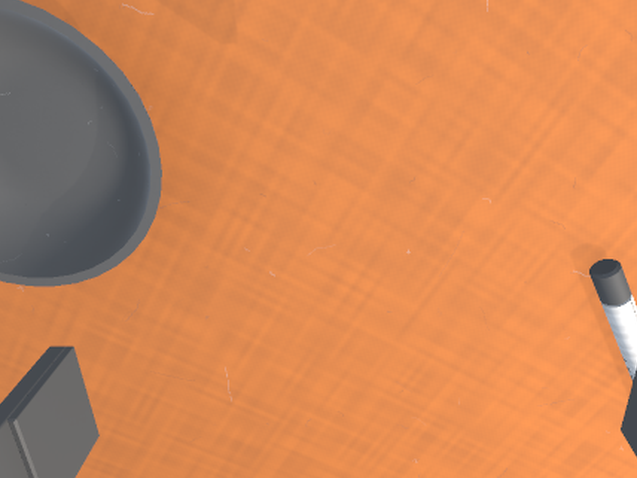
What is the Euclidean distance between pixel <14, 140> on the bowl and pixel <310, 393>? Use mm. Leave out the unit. 134
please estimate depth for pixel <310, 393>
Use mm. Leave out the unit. 210
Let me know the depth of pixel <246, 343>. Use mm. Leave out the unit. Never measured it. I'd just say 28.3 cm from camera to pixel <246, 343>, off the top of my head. 201
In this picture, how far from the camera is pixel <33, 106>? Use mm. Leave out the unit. 163
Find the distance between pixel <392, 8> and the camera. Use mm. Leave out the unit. 150
